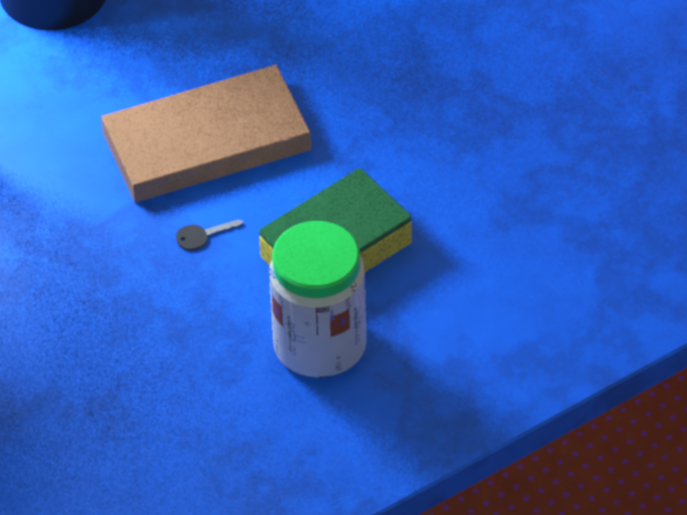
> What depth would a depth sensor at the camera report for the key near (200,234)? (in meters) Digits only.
3.4
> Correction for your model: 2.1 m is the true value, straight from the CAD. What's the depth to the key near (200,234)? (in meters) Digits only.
2.1
